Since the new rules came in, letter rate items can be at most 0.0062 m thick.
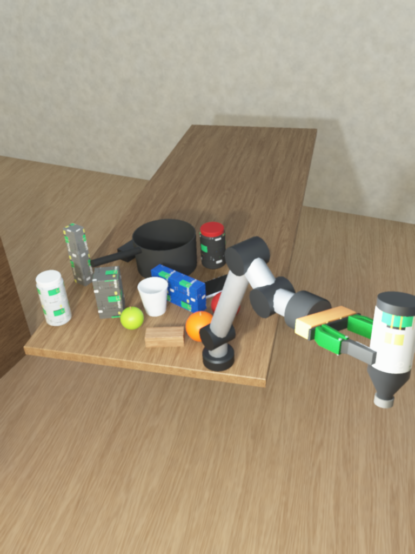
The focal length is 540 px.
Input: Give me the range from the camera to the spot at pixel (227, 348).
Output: approximately 1.36 m
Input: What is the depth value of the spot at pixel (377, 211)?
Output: approximately 3.69 m
